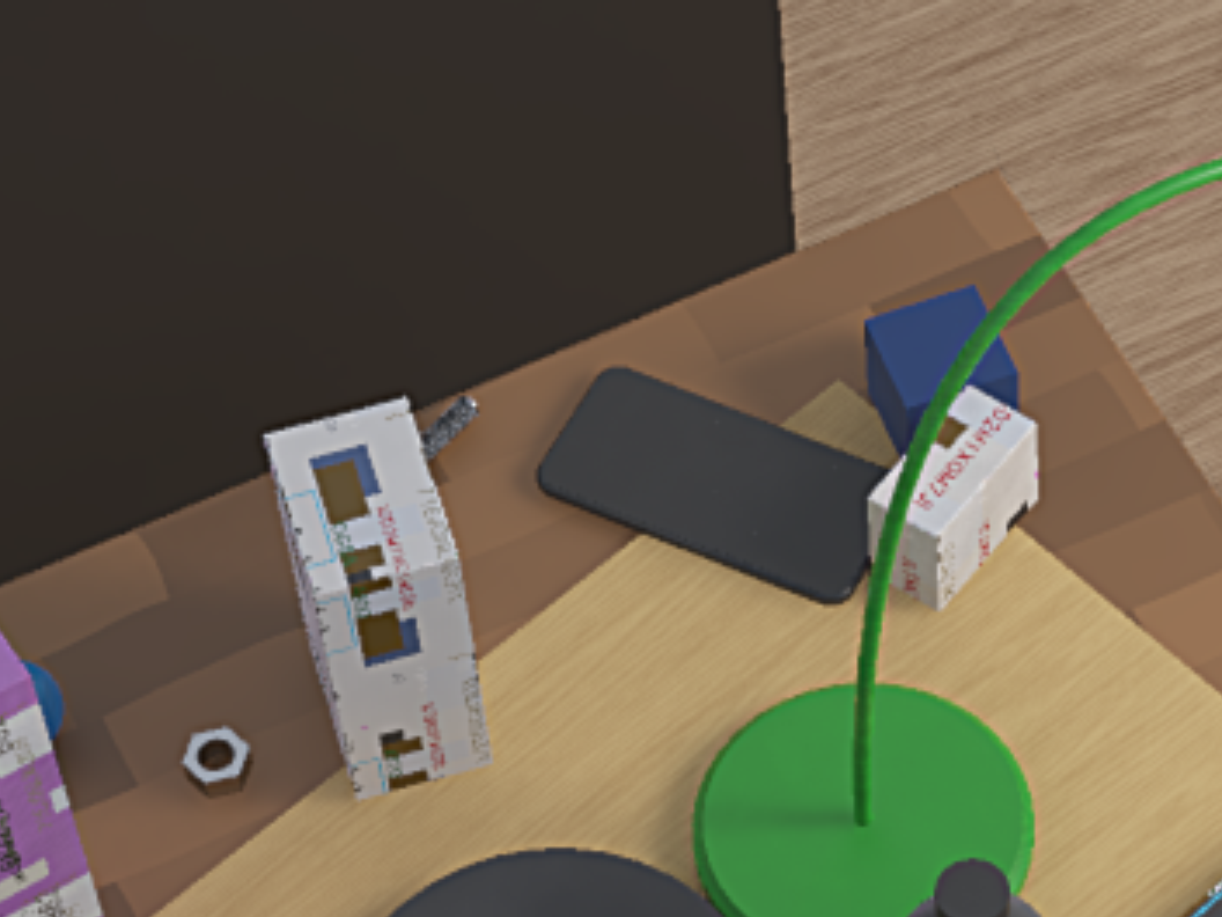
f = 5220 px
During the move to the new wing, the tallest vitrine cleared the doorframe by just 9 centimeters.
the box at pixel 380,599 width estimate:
6 centimeters
